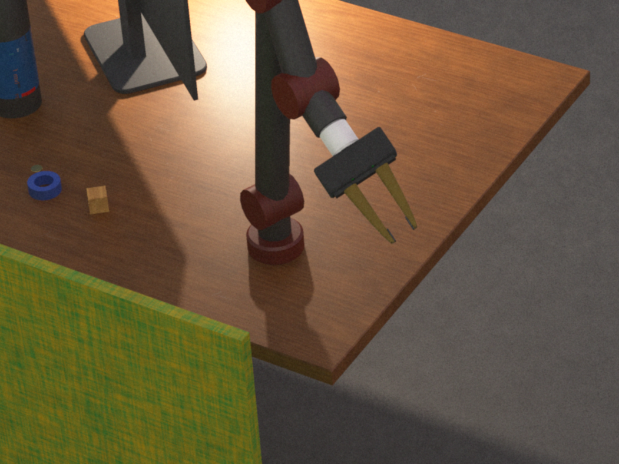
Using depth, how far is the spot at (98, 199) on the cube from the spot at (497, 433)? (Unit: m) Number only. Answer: 1.05
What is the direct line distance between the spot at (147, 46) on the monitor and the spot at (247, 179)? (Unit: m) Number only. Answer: 0.42
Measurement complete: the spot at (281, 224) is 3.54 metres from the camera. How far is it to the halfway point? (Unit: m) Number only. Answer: 1.77
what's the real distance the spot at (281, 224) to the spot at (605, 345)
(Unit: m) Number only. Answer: 1.09
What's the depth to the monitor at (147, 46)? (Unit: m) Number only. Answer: 4
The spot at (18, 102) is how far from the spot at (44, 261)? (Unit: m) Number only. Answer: 0.68
